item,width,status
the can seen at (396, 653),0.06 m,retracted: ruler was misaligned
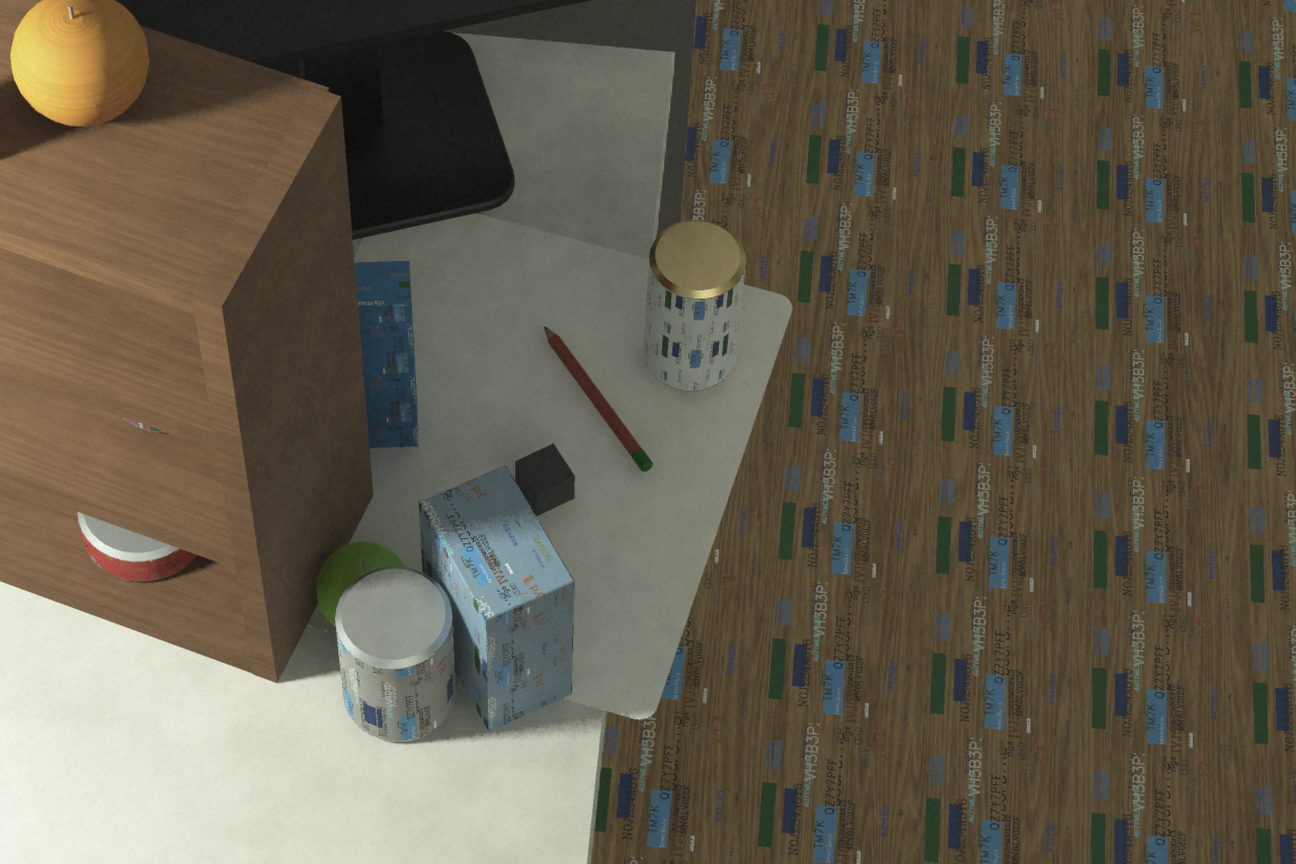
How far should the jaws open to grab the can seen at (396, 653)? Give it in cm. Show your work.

Depth ≈ 194.1 cm
Endpoints: (339, 657), (452, 651)
Size in the image = √((452 − 339)² + (657 − 651)²) = 113 px
Focal length ≈ 3060 px
True size = depth × size in the image / focal length = 194.1 × 113 / 3060 = 7.2 cm
